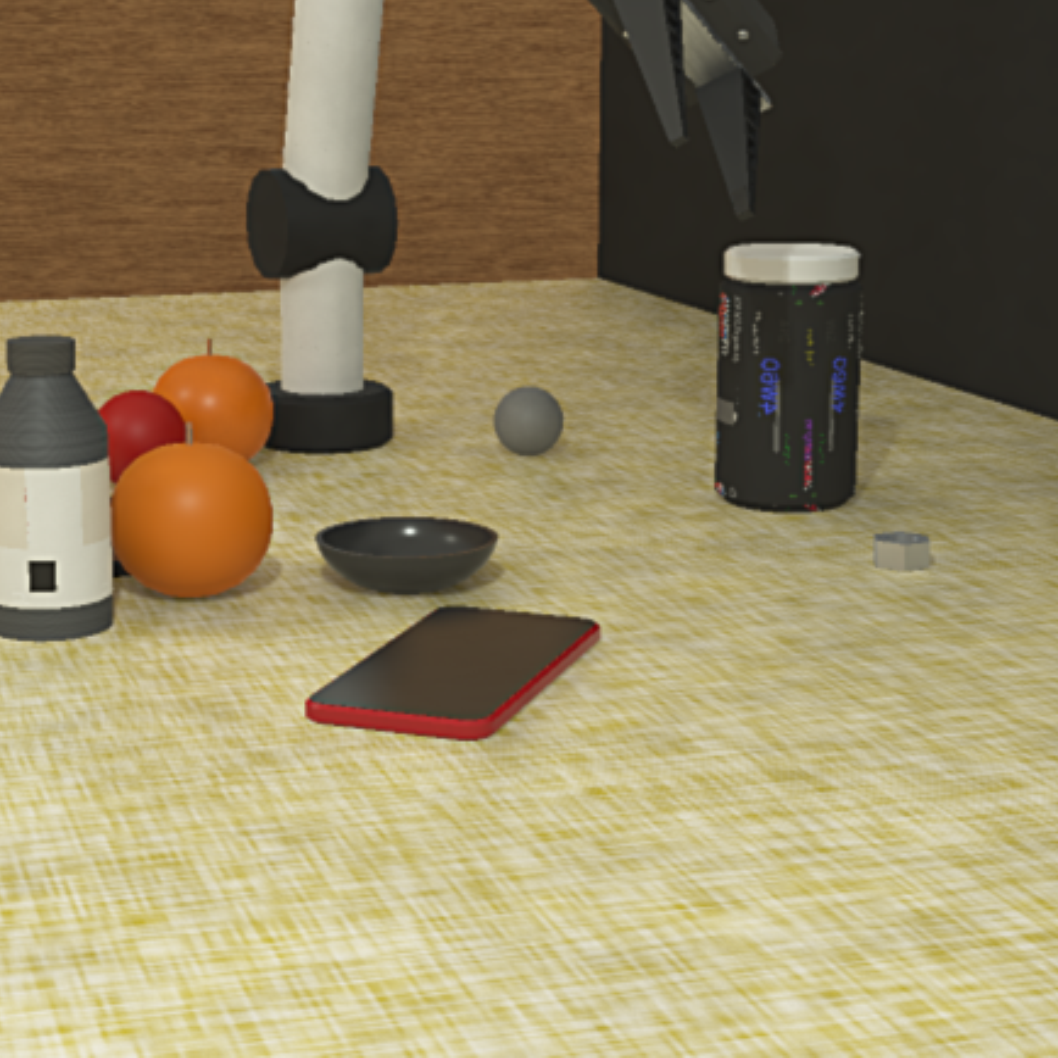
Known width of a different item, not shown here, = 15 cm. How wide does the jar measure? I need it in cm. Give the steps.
Distance from the camera ≈ 124.8 cm
Edge pixels: (716, 376), (858, 380)
Size in pixels = sqrt((858 - 716)^2 + (380 - 376)^2) = 142 px
Focal length ≈ 2310 px
Actual size = distance from the camera * size in pixels / focal length = 124.8 * 142 / 2310 = 7.7 cm
